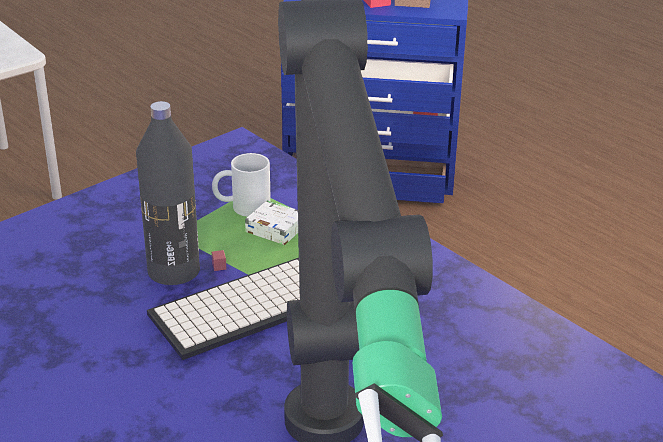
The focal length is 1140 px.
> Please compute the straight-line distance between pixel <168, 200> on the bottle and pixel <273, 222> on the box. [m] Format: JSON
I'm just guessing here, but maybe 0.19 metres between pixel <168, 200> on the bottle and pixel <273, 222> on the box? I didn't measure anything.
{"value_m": 0.26}
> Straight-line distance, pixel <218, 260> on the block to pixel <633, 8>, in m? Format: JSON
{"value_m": 3.27}
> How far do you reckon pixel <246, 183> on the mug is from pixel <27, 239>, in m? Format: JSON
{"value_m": 0.4}
